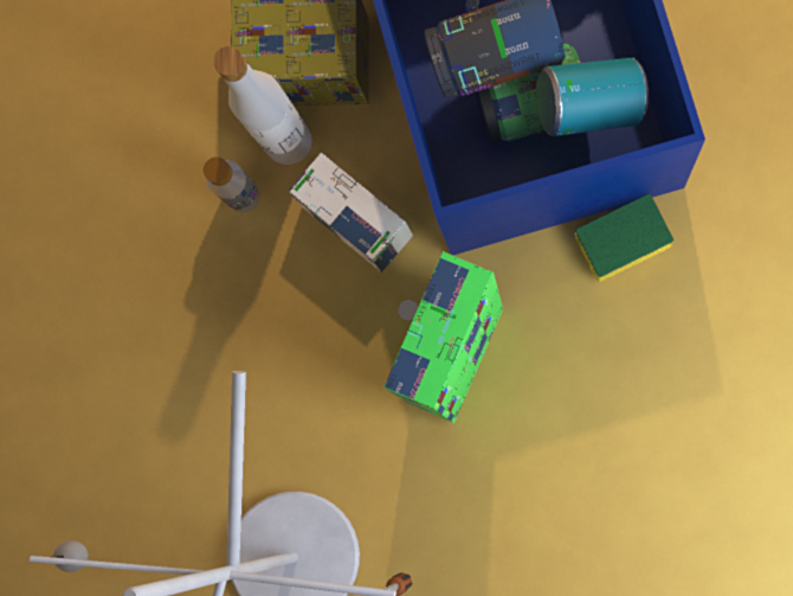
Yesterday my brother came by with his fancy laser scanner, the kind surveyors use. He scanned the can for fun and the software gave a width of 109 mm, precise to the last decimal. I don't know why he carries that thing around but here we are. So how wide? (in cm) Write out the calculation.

Actual size = 10.9 cm, as given
Answer: 10.9 cm
